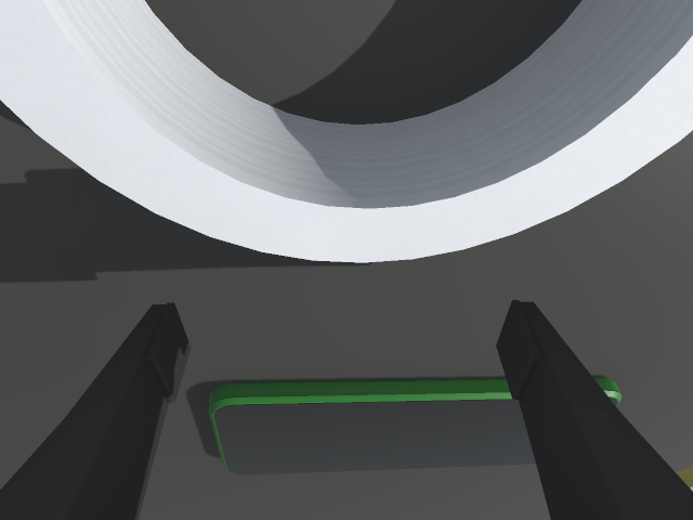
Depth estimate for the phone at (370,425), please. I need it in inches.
roughly 6.8 inches
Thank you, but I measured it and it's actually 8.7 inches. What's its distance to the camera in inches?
8.7 inches
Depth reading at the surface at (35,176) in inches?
roughly 4.6 inches
